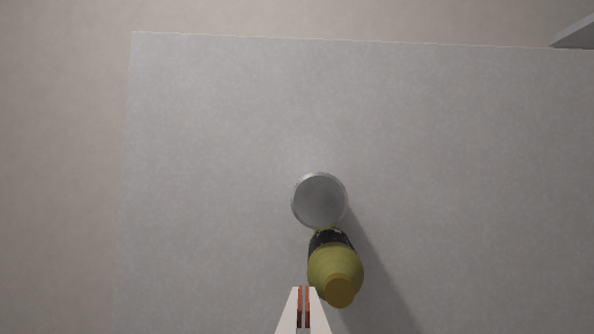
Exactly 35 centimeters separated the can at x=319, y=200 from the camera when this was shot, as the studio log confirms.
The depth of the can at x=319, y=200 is 35 centimeters.
